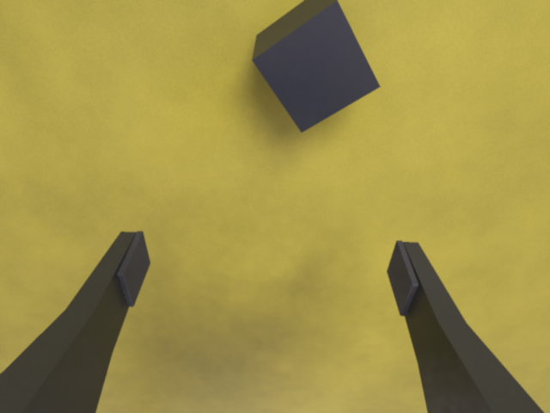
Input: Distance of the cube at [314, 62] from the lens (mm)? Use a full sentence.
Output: In camera coordinates, the cube at [314, 62] has a depth of 112 mm.
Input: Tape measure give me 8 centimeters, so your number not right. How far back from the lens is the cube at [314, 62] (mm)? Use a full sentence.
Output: Relative to the camera, the cube at [314, 62] sits at a depth of 80 mm.
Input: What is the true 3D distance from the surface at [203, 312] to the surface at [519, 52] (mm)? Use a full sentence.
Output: The straight-line distance between the surface at [203, 312] and the surface at [519, 52] is 151 mm.
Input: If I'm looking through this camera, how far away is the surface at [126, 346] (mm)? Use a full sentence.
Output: Along the camera's viewing axis, the surface at [126, 346] is 189 mm out.
